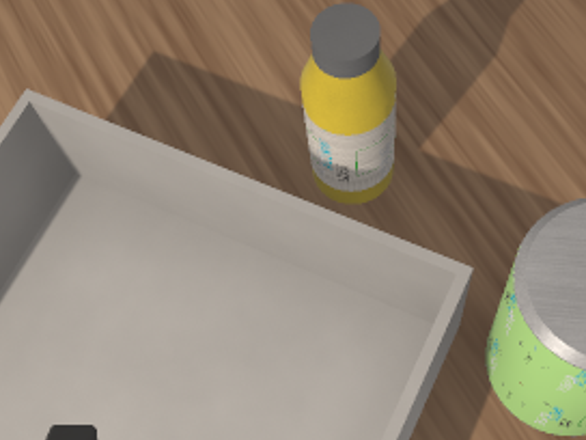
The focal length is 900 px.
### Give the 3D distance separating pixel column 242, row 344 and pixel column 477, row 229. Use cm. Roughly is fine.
14 centimetres

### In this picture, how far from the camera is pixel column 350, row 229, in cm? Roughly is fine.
40 centimetres

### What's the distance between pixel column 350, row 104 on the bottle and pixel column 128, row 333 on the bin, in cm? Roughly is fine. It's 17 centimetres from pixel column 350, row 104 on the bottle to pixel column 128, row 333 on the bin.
17 centimetres

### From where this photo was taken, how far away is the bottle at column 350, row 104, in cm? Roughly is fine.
42 centimetres

